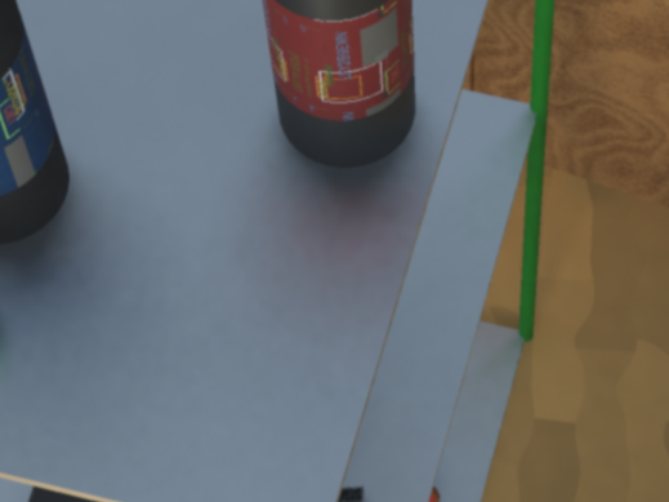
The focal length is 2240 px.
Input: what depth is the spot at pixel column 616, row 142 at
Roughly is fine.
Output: Looks like 1.62 meters.
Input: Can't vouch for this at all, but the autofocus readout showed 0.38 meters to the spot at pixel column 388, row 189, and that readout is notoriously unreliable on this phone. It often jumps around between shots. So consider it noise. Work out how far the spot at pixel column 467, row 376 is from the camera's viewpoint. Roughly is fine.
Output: Roughly 1.61 meters from the viewpoint.
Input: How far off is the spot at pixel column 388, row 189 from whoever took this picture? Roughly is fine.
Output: I'd estimate 0.96 meters.
